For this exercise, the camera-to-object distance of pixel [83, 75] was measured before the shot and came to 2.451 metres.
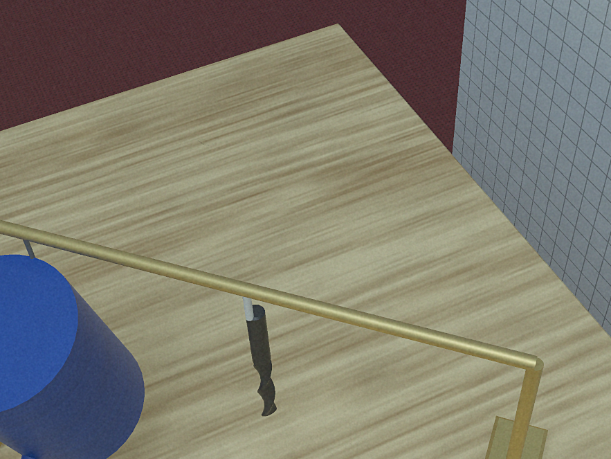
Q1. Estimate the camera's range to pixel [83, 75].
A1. 2.451 metres

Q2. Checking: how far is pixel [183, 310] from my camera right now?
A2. 0.648 metres

